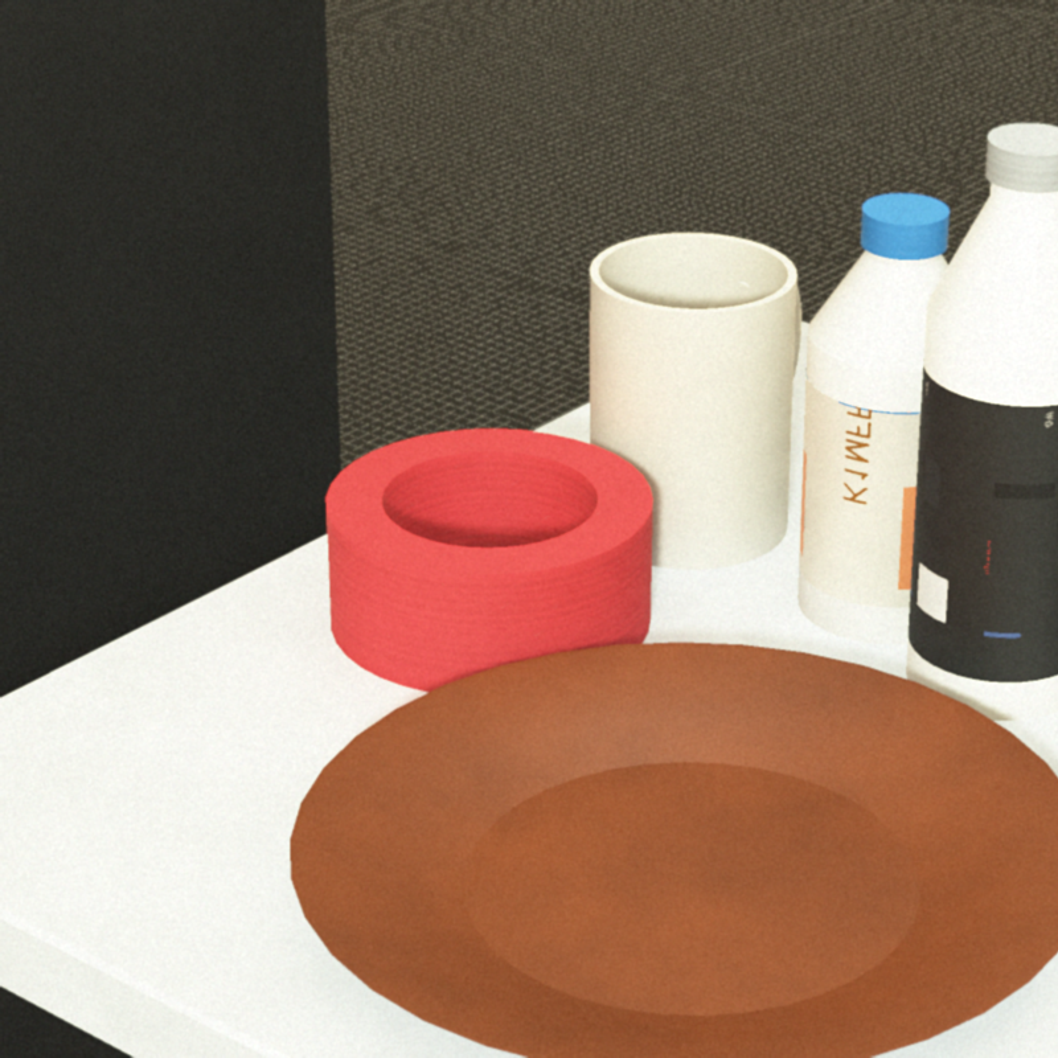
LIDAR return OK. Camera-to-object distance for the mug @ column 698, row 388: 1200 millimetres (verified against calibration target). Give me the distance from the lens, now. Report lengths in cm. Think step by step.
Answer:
Depth ≈ 120.0 cm (as stated)
So the depth is 120.0 cm.
